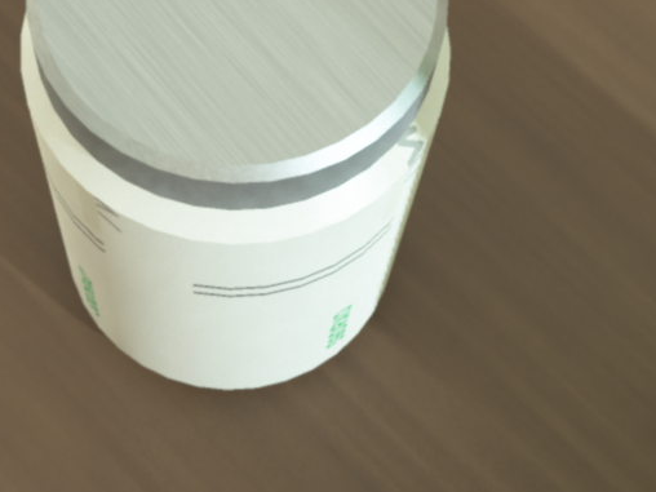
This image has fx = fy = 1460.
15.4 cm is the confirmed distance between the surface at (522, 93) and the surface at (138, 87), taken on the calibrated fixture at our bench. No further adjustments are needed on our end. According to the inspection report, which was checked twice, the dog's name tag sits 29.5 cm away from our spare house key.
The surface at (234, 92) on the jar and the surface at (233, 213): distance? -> about 2.1 cm
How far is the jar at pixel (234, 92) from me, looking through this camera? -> about 22.5 cm
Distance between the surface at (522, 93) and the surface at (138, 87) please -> 15.4 cm
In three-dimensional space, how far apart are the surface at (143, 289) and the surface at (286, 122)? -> about 6 cm
